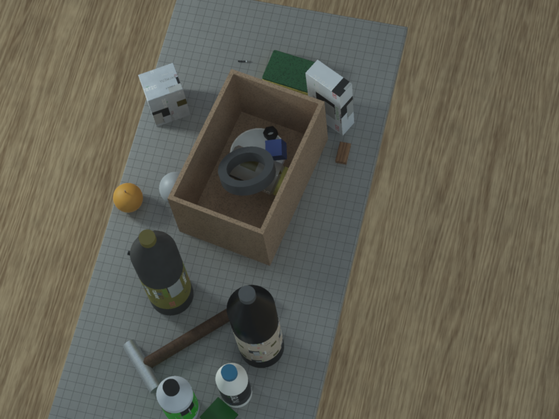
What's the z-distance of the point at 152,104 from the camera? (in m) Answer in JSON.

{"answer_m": 2.9}

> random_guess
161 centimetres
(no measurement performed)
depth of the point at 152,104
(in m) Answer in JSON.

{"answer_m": 2.9}

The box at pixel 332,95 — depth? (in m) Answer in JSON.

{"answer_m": 2.82}

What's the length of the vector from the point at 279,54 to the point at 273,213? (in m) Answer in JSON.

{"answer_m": 0.44}

